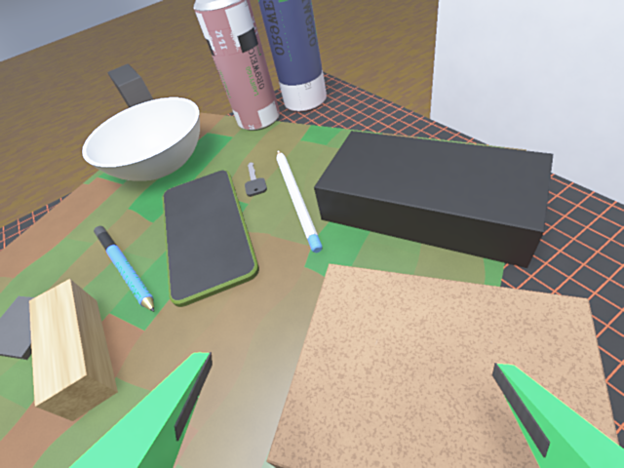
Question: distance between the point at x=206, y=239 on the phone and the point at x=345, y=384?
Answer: 19.2 centimeters

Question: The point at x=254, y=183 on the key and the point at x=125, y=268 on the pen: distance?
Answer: 13.7 centimeters

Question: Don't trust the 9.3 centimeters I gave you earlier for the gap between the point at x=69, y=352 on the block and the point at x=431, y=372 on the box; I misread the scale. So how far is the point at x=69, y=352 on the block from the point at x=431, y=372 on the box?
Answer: 21.5 centimeters

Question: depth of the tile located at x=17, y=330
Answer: 27.6 centimeters

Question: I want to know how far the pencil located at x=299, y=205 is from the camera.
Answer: 30.9 centimeters

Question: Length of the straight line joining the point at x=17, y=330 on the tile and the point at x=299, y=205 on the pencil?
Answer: 24.3 centimeters

